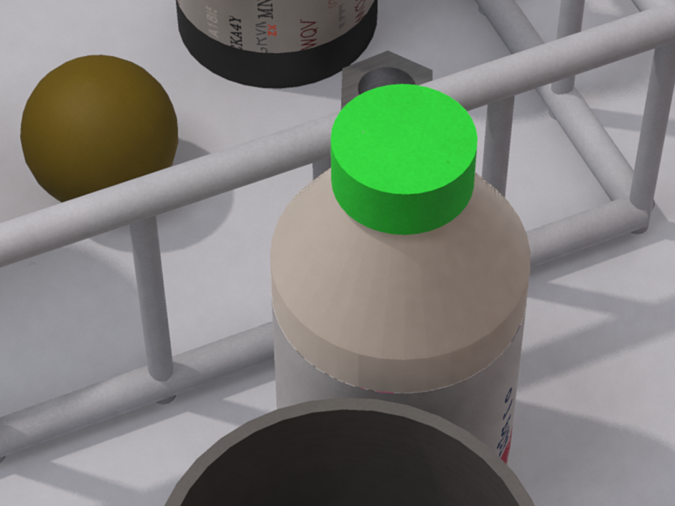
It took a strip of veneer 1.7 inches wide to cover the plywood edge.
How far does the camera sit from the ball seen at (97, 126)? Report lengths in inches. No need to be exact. Maybe 21 inches.
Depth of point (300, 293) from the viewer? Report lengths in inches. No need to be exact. The camera is 17 inches from point (300, 293).
